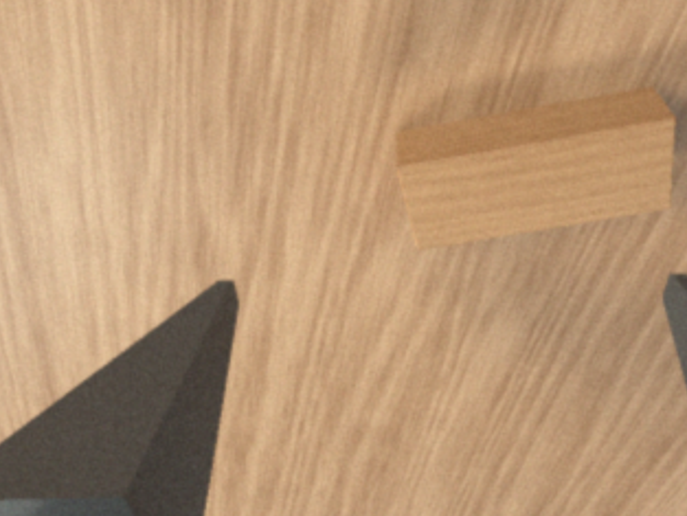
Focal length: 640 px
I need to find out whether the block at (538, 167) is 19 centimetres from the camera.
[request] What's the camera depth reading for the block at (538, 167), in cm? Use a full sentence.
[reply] The distance from the camera to the block at (538, 167) is 14.6 cm.
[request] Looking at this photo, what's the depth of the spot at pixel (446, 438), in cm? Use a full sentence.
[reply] The camera is separated from the spot at pixel (446, 438) by 25 cm.
